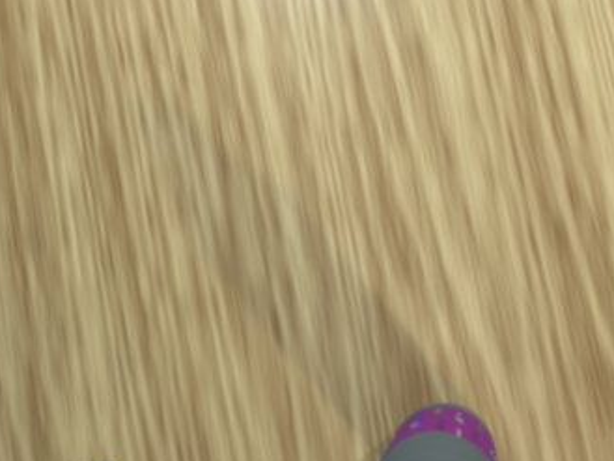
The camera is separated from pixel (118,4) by 42 centimeters.
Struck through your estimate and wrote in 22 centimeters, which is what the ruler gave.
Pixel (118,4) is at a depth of 22 centimeters.
